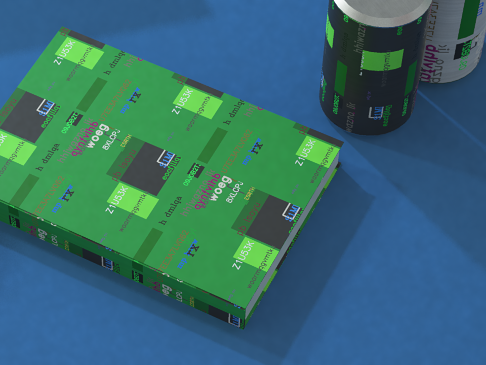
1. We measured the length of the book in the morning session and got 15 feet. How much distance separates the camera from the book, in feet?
4 feet
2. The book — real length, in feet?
Roughly 0.7 feet. The 15 feet figure must have the wrong number or unit.
